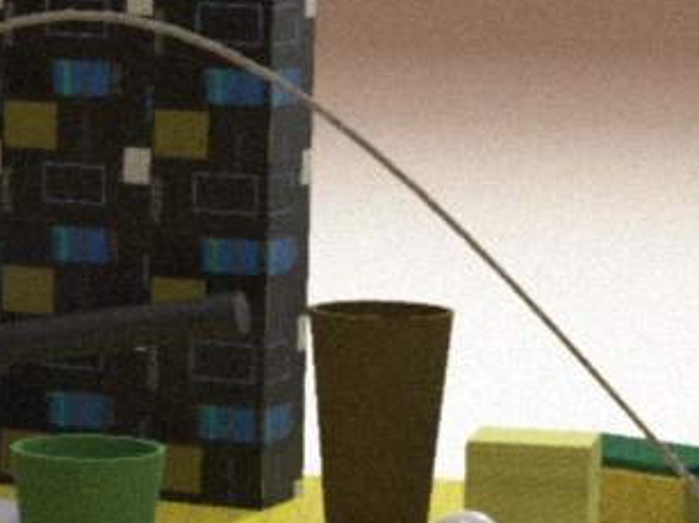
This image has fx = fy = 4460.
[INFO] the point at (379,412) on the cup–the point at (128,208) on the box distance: 0.2 m
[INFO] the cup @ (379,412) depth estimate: 2.2 m
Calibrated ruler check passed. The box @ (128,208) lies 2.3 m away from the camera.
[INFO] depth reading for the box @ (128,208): 2.3 m
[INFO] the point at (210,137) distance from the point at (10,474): 0.2 m
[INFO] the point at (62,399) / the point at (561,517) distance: 0.3 m
